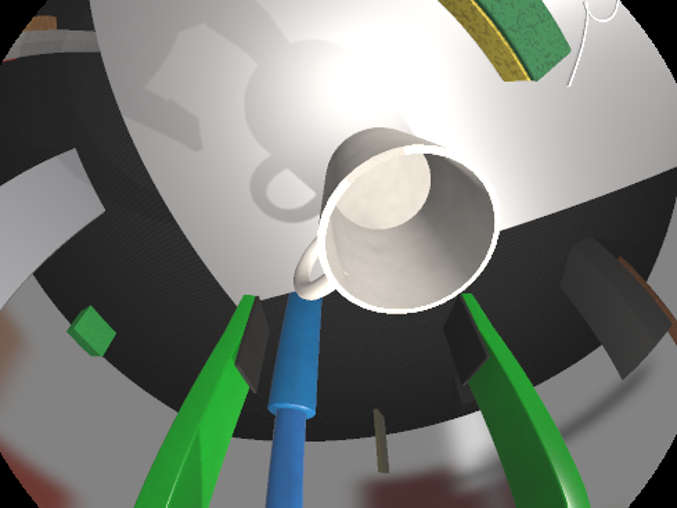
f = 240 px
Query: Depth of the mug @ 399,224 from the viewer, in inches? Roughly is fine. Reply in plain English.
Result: Looks like 7 in.
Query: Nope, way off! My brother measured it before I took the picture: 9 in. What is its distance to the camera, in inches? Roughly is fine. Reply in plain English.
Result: 9 in, going by the figure you gave.
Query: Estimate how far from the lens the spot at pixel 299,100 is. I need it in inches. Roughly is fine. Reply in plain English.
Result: The depth is 7 in.
